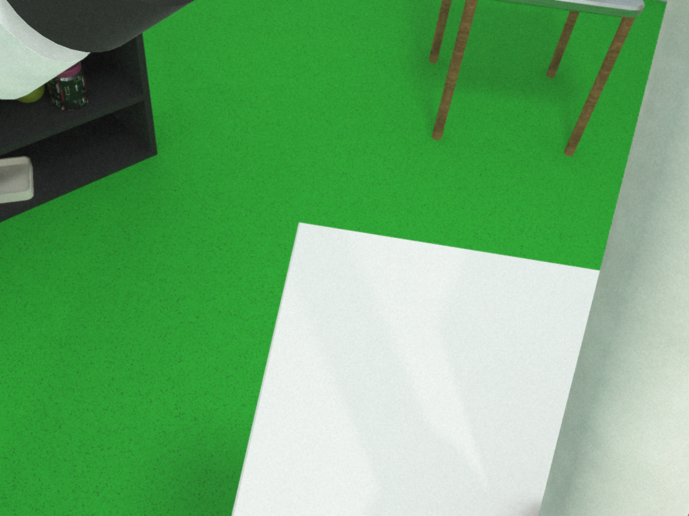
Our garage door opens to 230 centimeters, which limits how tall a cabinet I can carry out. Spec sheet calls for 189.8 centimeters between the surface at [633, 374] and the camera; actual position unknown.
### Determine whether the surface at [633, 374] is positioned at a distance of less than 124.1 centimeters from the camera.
Yes.

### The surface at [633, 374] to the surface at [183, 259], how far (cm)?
148.2 centimeters.

